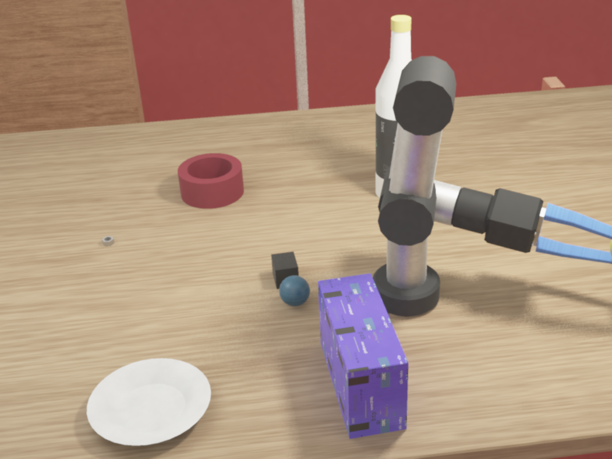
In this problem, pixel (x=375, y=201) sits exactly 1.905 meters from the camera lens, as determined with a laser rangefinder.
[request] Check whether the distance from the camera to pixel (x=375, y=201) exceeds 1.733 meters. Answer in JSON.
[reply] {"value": true}
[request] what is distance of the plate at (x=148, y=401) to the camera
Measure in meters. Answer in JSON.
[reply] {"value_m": 1.392}
